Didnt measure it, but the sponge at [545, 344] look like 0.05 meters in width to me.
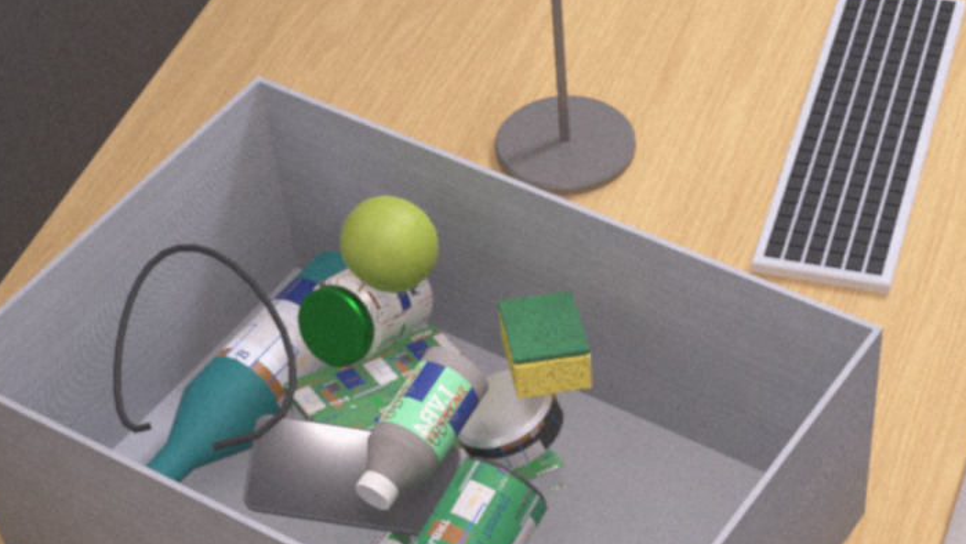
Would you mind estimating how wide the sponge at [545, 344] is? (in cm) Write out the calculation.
Depth ≈ 163.6 cm
Endpoints: (506, 350), (585, 338)
Apparent size = √((585 − 506)² + (350 − 338)²) = 80 px
Focal length ≈ 2100 px
Real size = depth × apparent size / focal length = 163.6 × 80 / 2100 = 6.2 cm
